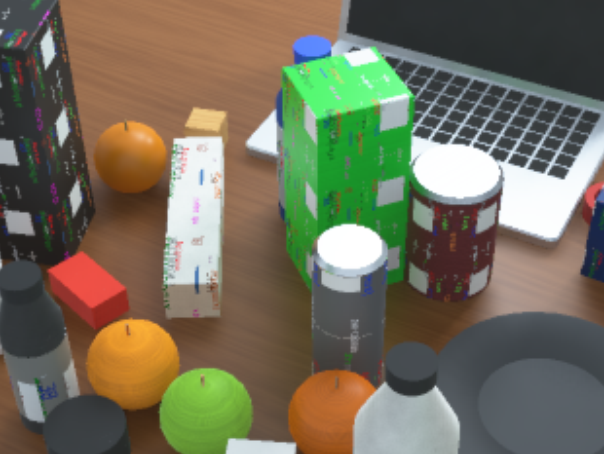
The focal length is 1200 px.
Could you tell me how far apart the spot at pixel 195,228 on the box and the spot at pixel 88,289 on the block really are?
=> 10.1 centimetres
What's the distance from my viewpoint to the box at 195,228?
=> 99.3 centimetres
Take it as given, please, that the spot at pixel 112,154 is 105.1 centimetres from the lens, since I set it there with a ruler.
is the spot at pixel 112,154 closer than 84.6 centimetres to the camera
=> no
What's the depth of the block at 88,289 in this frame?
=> 96 centimetres
